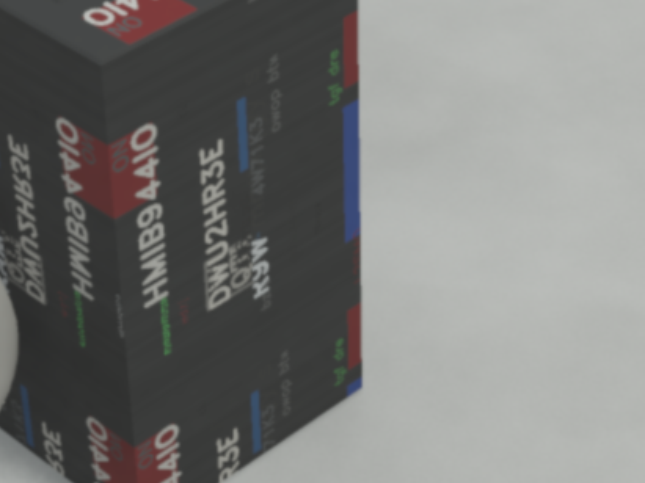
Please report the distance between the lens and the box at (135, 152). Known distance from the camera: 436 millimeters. 436 millimeters
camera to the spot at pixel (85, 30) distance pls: about 427 millimeters
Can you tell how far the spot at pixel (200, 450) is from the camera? about 493 millimeters
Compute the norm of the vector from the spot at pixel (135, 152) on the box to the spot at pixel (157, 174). about 9 millimeters
